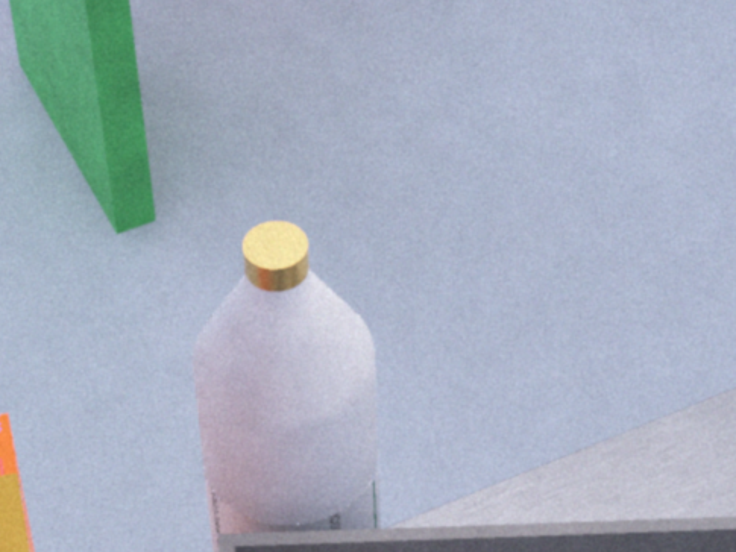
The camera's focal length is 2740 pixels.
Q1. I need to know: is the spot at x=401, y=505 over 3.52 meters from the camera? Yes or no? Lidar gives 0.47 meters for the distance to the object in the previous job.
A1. No.

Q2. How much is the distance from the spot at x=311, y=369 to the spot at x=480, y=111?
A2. 1.59 meters.

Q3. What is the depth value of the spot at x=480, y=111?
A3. 2.86 meters.

